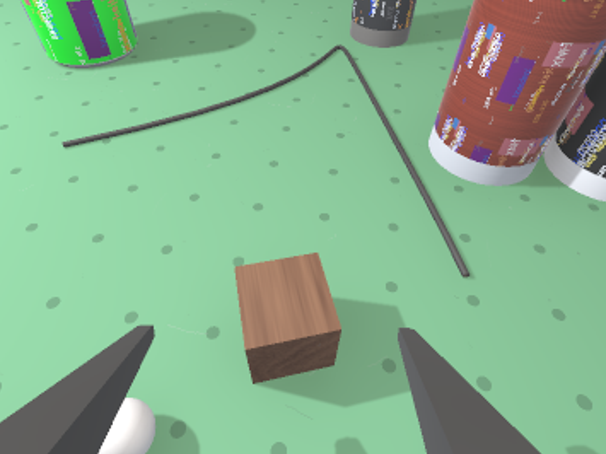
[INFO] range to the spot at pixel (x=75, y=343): 6.4 in
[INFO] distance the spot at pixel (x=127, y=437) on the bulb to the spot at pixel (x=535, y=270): 7.4 in
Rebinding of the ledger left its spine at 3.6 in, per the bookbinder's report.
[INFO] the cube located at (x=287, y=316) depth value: 5.3 in
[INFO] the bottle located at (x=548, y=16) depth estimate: 6.2 in
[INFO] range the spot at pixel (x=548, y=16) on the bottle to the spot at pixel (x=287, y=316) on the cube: 6.4 in
